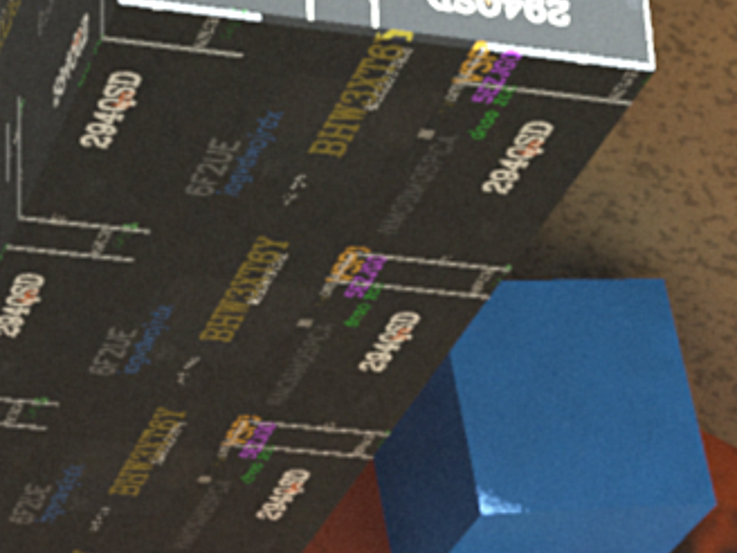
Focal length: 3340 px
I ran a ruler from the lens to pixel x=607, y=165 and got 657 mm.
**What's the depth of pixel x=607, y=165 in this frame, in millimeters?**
657 mm

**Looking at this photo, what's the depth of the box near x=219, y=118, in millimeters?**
455 mm

